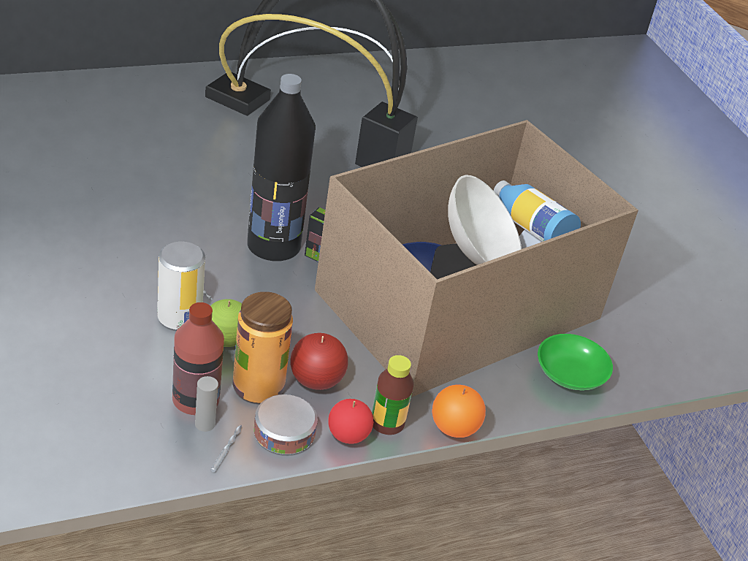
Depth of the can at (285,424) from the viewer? 1.59 m
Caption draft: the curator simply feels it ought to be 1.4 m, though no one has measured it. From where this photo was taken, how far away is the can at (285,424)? 1.59 m
